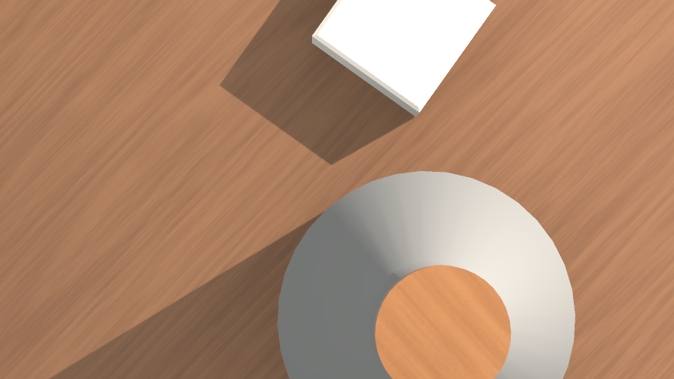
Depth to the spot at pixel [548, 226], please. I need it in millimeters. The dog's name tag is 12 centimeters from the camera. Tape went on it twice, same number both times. 1040 millimetres
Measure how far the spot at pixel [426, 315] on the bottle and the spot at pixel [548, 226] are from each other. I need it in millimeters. 305 millimetres
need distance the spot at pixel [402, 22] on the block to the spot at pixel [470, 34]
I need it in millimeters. 21 millimetres
